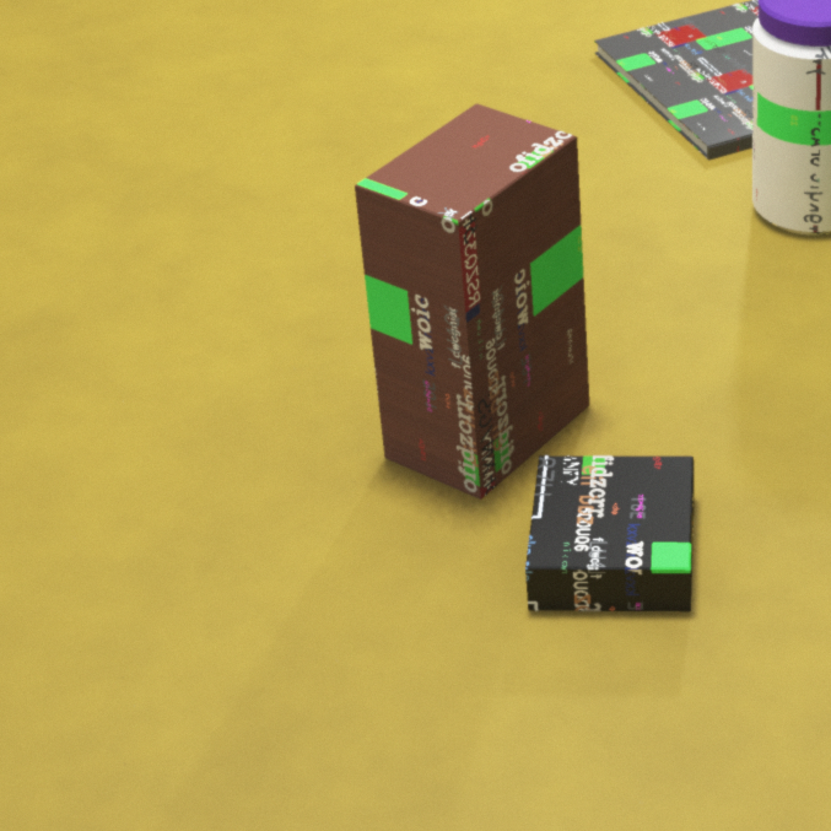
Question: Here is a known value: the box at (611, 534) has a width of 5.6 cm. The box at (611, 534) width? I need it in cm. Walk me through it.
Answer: Real size ≈ 5.6 cm, as given
So the width is 5.6 cm.
